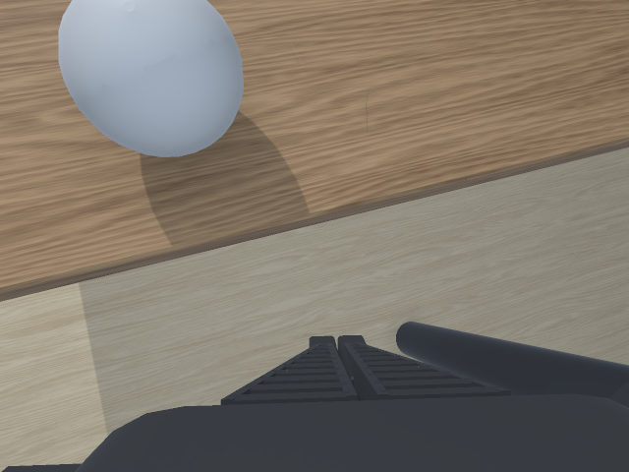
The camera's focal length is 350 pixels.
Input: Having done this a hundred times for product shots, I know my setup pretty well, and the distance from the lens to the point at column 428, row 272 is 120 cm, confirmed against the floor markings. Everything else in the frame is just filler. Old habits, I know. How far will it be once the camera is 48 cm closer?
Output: 72 cm.
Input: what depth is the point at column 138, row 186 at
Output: Approx. 19.9 cm.
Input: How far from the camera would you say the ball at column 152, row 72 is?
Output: Approx. 13.5 cm.
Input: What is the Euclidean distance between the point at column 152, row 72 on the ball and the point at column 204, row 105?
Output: Approx. 2.3 cm.
